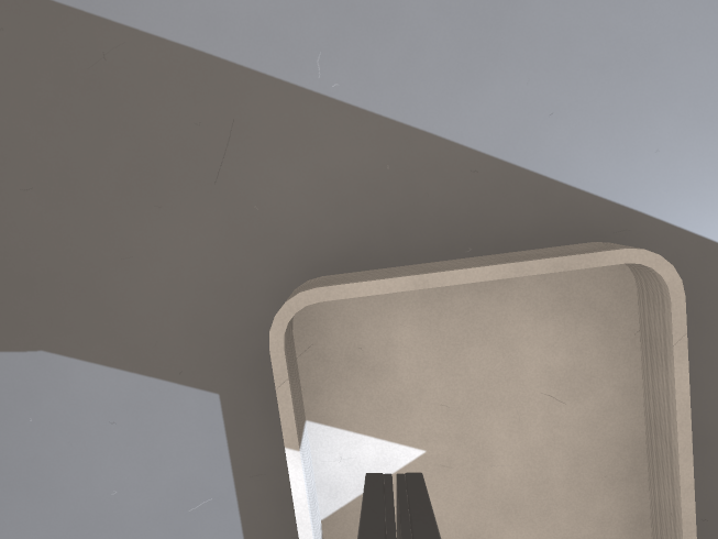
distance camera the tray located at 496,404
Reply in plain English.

The camera sees the tray located at 496,404 at a depth of 7.5 inches.

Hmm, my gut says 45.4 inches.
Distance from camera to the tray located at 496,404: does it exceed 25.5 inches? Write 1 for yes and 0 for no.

0

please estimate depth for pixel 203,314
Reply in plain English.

The camera is separated from pixel 203,314 by 7.4 inches.

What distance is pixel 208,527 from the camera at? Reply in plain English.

The camera sees pixel 208,527 at a depth of 7.9 inches.

